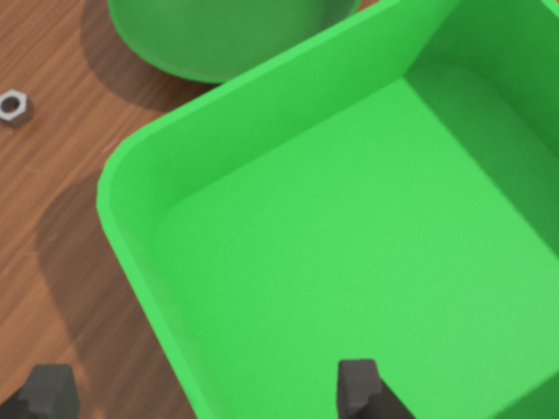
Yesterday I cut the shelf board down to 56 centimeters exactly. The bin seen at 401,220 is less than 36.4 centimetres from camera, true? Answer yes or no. yes
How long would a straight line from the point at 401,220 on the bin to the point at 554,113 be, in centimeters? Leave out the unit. 9.7
